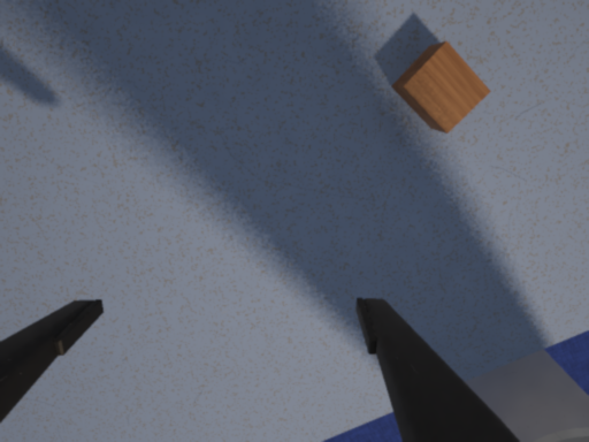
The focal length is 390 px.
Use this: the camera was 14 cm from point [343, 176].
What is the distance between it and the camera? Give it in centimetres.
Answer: 14cm
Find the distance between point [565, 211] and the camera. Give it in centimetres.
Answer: 14.5cm
